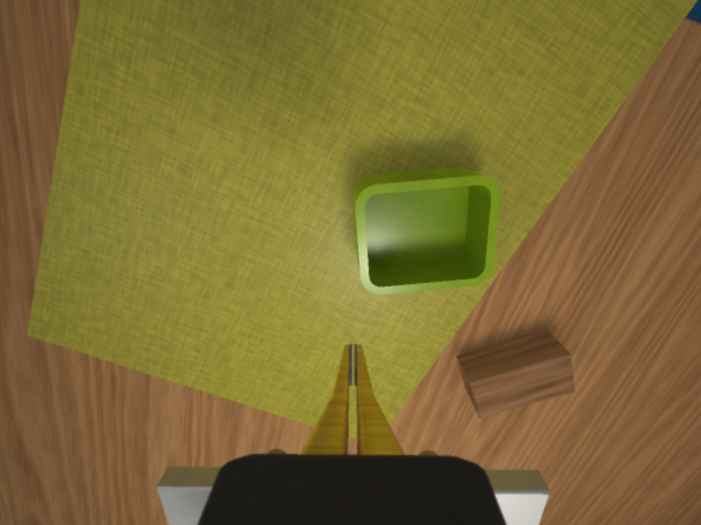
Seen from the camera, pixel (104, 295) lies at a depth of 30.4 cm.
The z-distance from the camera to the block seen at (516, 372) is 30.8 cm.
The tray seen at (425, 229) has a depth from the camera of 28.8 cm.
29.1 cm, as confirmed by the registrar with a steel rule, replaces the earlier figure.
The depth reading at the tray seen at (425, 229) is 29.1 cm.
